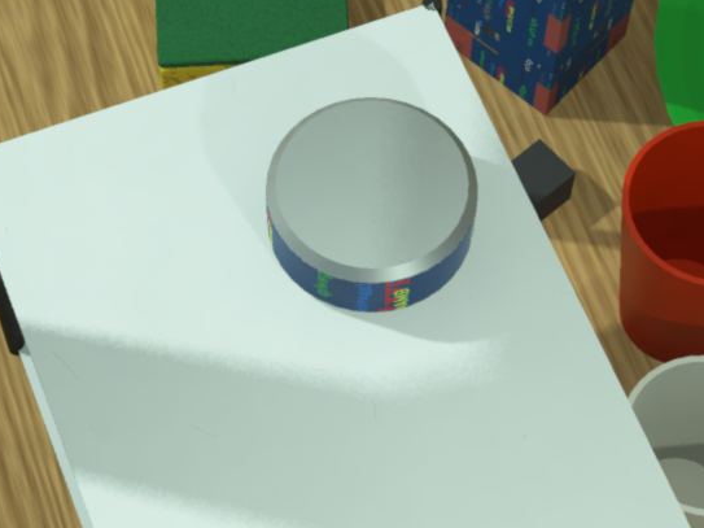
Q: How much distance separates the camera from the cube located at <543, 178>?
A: around 106.5cm
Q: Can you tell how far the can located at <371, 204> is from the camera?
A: around 83.3cm
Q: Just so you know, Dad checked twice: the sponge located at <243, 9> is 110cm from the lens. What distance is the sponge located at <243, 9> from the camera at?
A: 110cm
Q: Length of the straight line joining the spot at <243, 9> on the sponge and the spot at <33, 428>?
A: around 24.8cm
